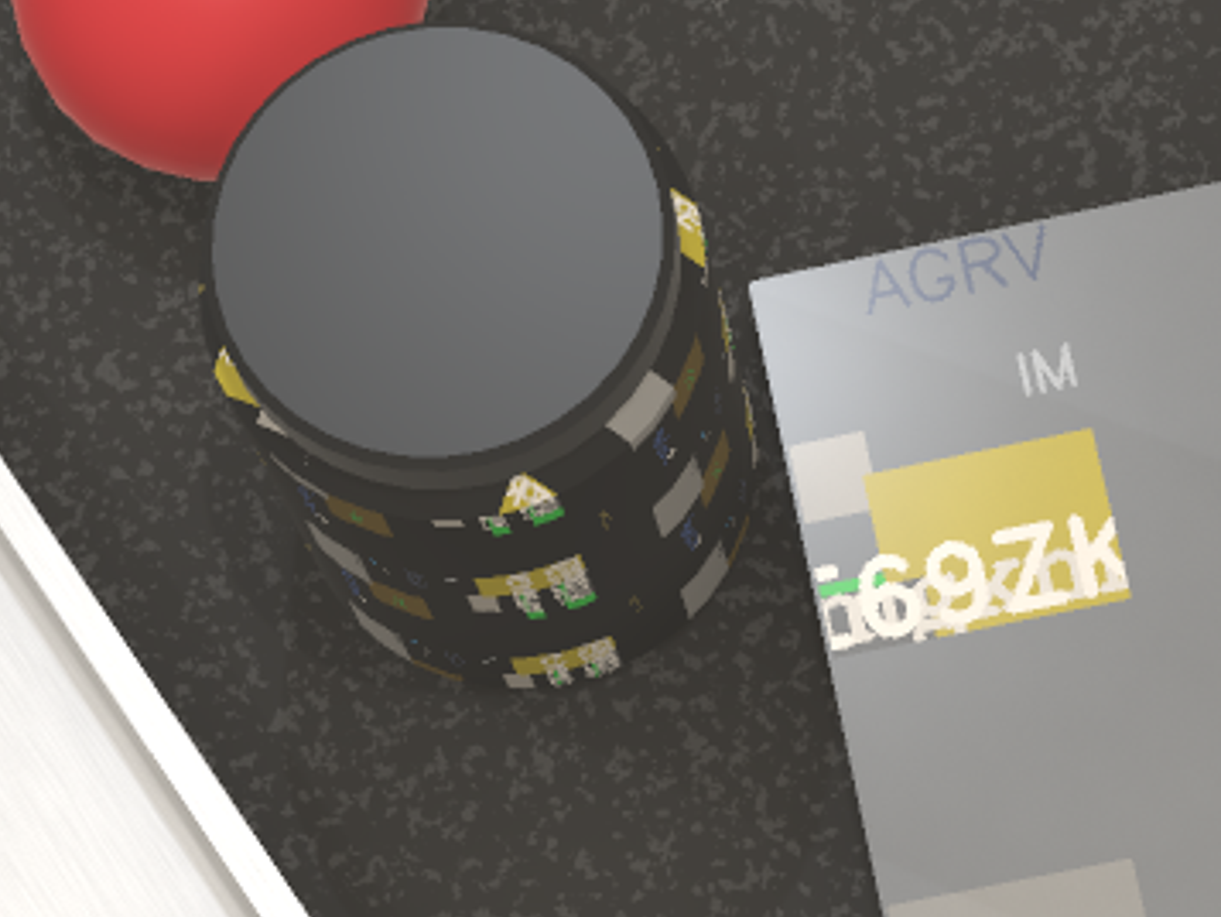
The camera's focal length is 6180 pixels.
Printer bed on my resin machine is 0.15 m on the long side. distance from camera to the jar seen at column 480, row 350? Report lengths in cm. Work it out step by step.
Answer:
Real size ≈ 8.4 cm
Edges: (265, 463), (705, 243)
Size in the image = √((705 - 265)² + (463 - 243)²) = 492 px
Distance from the camera = focal length · real size / size in the image = 6180 · 8.4 / 492 = 105.5 cm
